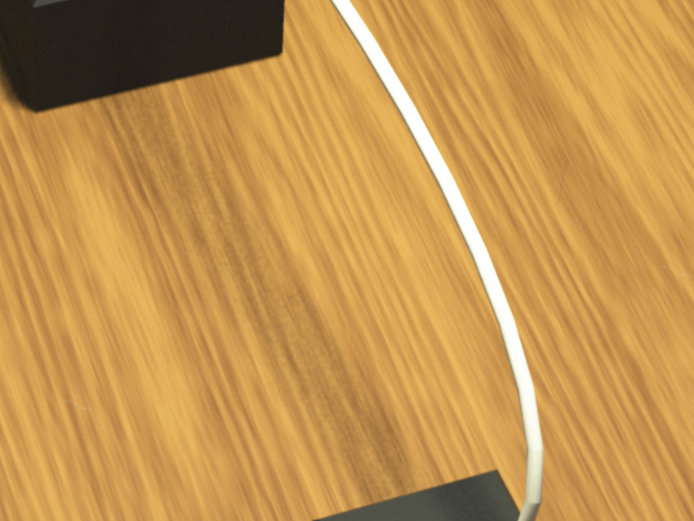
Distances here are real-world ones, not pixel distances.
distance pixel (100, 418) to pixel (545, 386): 0.2 m
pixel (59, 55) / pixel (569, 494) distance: 0.3 m
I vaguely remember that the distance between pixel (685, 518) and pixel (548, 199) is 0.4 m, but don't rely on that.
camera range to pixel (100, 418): 1.4 m
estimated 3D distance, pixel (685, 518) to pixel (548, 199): 0.2 m
